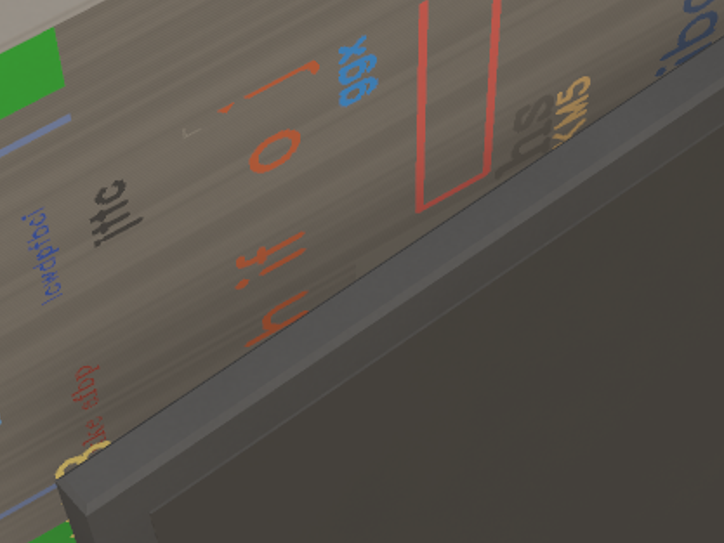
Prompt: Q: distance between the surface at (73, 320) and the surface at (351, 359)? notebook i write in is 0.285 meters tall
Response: Approximately 0.042 meters

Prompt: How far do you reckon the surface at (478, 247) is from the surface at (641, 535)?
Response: Approximately 0.112 meters

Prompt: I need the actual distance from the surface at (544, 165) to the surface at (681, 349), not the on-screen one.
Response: Approximately 0.064 meters

